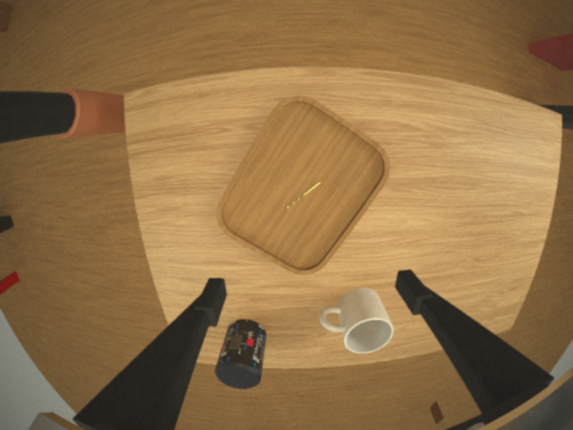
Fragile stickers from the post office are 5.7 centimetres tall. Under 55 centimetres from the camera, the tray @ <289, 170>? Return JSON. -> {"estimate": true}
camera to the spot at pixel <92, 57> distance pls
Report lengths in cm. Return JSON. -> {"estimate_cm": 102}
